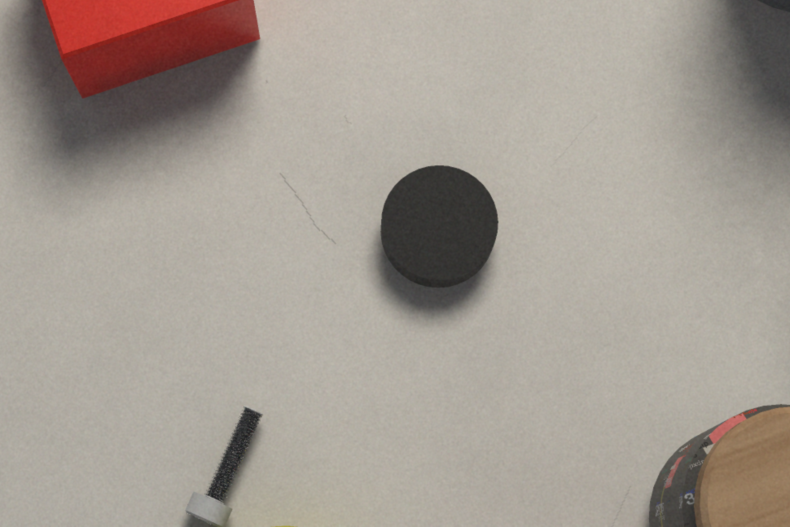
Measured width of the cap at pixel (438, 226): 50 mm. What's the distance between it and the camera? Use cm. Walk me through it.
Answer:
Actual size ≈ 5.0 cm, as given
Edges: (381, 226), (498, 226)
Apparent size = 498 − 381 = 117 px
Focal length ≈ 1990 px
Depth = focal length × actual size ÷ apparent size = 1990 × 5.0 ÷ 117 = 85.0 cm
